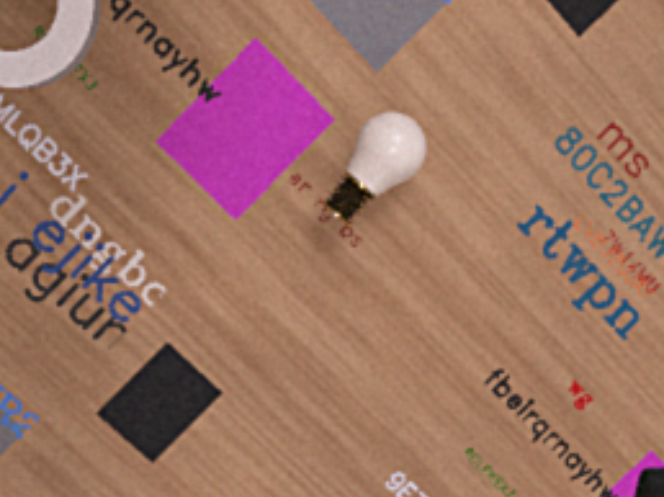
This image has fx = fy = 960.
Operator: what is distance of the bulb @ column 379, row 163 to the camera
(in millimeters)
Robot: The range from the camera to the bulb @ column 379, row 163 is 320 mm.
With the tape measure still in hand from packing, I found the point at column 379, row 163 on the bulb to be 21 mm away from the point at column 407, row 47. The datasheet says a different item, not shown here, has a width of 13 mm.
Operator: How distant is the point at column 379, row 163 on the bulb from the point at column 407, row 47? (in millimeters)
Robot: A string stretched from the point at column 379, row 163 on the bulb to the point at column 407, row 47 would measure 21 mm.
